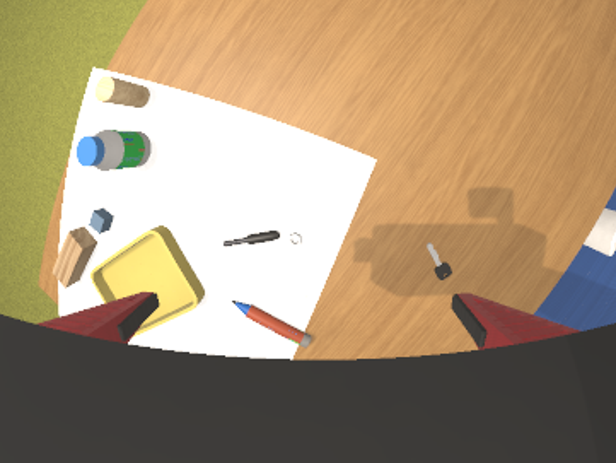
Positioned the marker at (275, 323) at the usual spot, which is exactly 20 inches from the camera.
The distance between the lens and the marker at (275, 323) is 20 inches.
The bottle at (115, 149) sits 15.1 inches from the camera.
